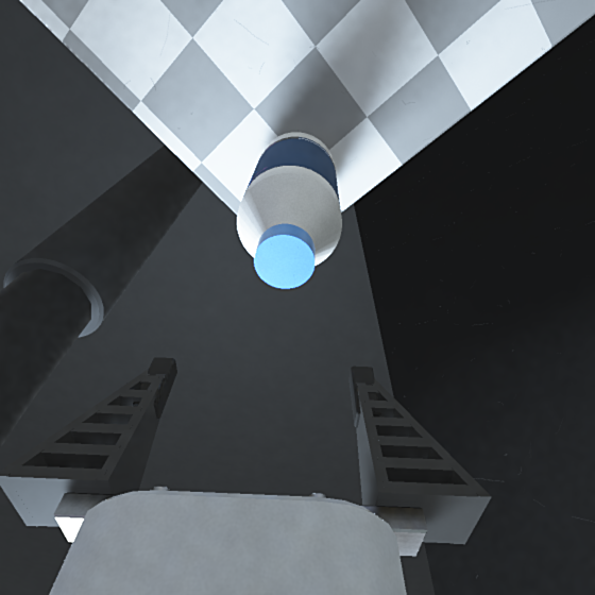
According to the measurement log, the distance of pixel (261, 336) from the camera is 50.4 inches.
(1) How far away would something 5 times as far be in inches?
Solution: 252 inches
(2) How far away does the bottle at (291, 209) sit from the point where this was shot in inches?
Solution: 8.2 inches
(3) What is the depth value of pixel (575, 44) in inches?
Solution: 25.8 inches
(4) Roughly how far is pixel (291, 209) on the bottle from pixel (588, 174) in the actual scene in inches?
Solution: 15.8 inches
